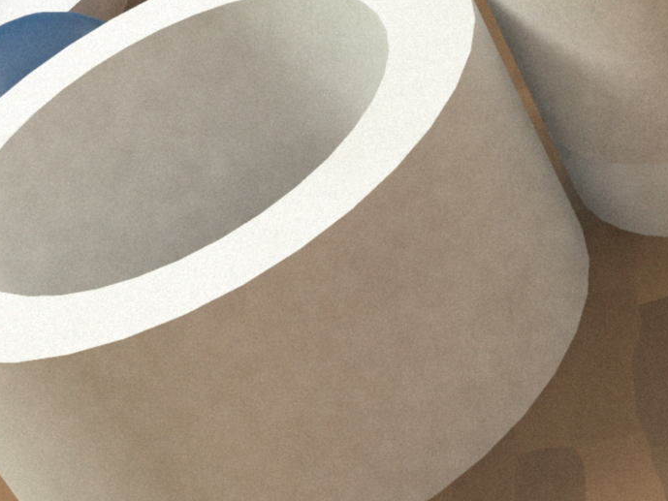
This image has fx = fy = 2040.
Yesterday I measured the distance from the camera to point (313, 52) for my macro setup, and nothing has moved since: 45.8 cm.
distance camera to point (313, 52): 45.8 cm.
